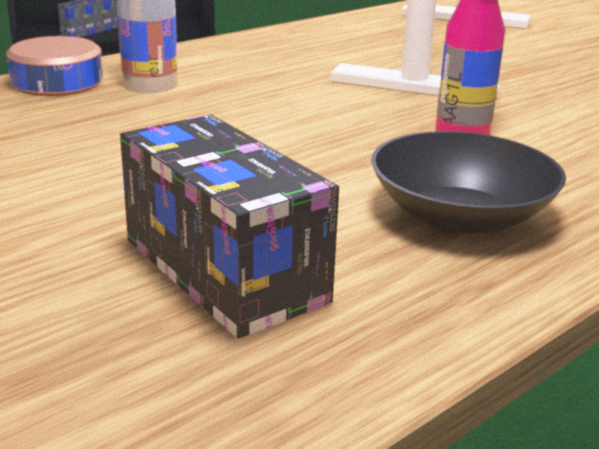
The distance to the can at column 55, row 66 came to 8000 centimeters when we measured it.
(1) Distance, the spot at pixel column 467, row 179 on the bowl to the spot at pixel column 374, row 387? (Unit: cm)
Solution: about 24.4 centimeters
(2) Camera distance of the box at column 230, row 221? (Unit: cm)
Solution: about 39.8 centimeters
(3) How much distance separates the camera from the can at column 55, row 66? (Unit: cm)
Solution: Roughly 73.7 centimeters. The 8000 centimeters figure must have the wrong number or unit.
